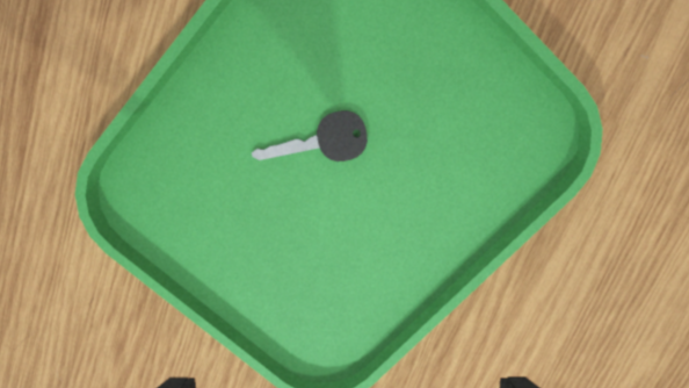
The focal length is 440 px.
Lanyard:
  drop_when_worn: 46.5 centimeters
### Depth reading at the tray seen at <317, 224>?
22.9 centimeters

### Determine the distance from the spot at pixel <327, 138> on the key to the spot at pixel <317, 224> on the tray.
4.5 centimeters

